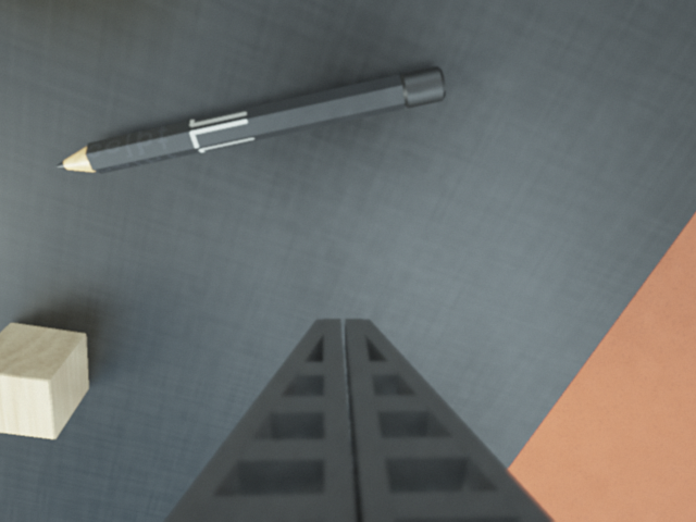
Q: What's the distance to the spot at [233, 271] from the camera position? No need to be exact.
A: 18 centimeters.
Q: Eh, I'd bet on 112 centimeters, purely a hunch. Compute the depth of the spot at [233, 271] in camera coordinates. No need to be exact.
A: 18 centimeters.
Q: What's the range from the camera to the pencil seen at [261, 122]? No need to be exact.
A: 15 centimeters.
